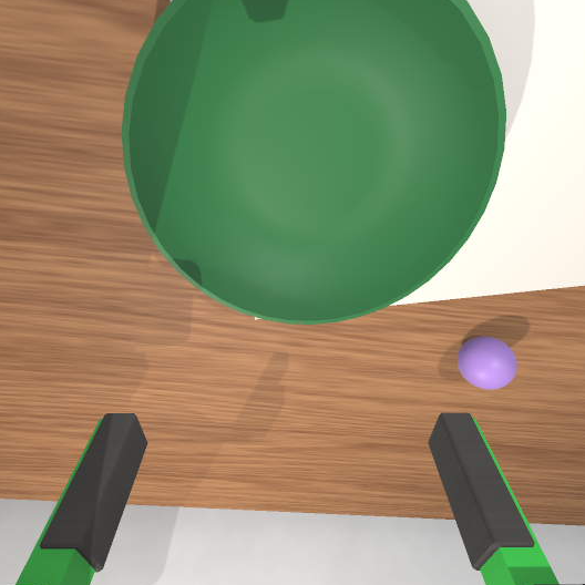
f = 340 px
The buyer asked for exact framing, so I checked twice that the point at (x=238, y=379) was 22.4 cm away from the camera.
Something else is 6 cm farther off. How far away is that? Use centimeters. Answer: That comes to 28.4 cm.
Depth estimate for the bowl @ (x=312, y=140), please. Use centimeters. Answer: 13 cm from the camera.
